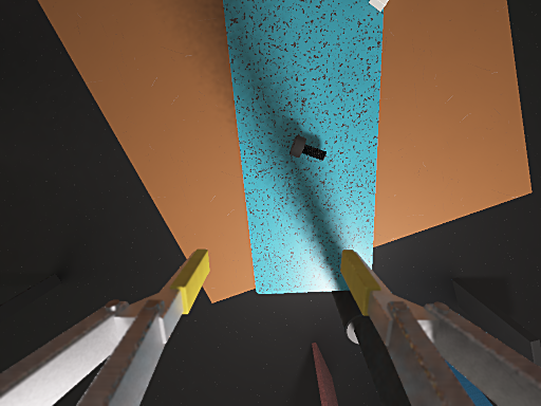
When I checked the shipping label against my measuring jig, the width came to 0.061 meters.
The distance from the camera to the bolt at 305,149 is 0.407 meters.
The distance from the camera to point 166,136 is 0.44 meters.
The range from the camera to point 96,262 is 1.624 meters.
